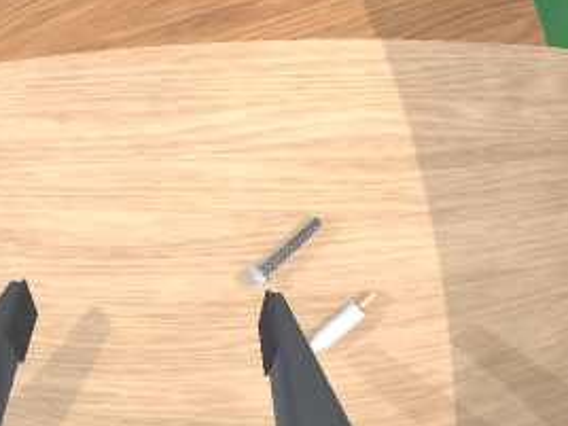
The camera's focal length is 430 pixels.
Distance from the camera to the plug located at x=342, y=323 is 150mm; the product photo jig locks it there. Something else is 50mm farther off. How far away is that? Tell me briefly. That comes to 200mm.
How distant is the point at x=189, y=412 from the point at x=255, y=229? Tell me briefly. Straight line: 82mm.
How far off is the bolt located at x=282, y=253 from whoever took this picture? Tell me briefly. 142mm from the camera.
